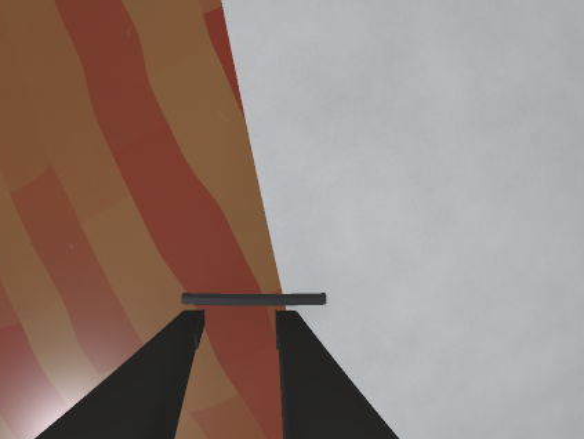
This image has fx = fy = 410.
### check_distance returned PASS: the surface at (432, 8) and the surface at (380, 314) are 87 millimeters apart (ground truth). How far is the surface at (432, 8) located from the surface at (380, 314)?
87 millimeters

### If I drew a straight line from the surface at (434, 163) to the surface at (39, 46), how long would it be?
122 millimeters

